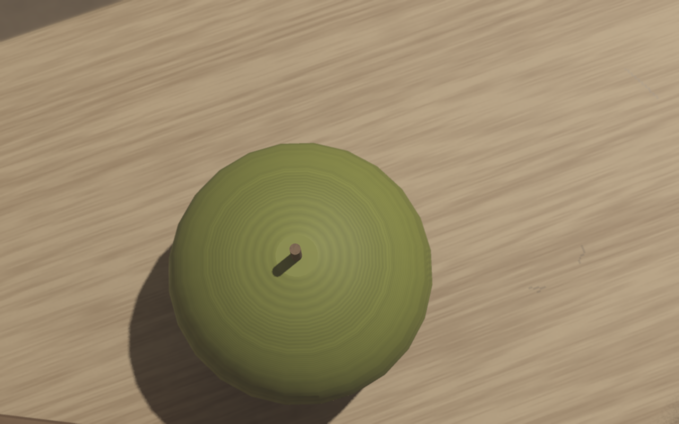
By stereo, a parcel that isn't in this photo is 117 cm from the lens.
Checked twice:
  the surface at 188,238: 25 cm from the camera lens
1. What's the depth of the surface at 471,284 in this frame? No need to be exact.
30 cm
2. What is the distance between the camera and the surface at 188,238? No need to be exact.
25 cm
